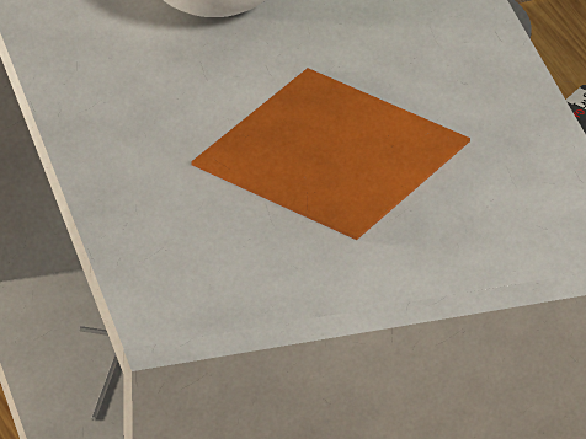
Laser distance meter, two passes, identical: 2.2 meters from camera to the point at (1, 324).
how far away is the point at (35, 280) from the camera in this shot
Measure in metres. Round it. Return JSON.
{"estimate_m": 2.2}
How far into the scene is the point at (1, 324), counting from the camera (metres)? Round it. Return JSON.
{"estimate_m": 2.2}
